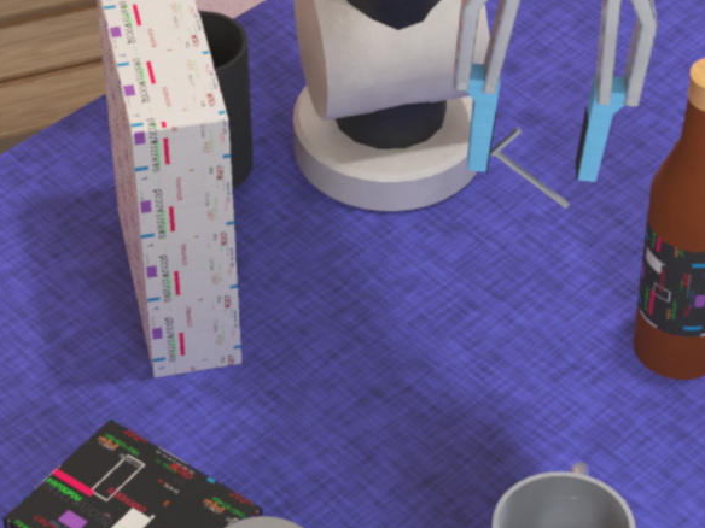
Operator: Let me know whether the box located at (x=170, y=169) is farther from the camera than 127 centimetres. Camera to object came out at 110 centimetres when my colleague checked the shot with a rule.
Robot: No.
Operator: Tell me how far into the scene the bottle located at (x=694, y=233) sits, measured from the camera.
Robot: 112 centimetres.
